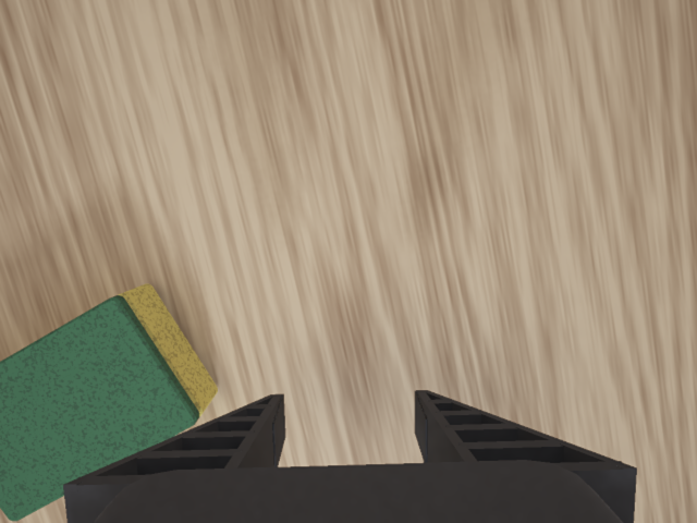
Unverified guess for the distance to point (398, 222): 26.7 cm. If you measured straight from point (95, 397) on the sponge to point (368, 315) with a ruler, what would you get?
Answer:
12.3 cm
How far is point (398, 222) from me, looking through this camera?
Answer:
19.3 cm
